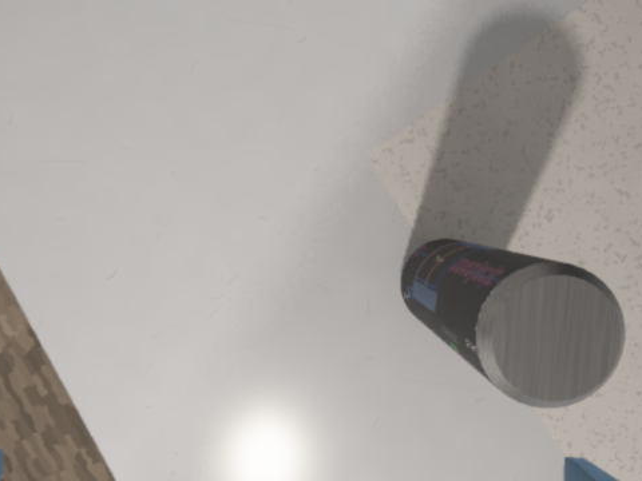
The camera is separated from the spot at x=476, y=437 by 33.5 cm.
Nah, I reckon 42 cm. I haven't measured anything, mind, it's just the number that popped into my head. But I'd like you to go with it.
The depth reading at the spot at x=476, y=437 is 33.5 cm.
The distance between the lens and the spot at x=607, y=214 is 33 cm.
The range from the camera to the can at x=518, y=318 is 19.2 cm.
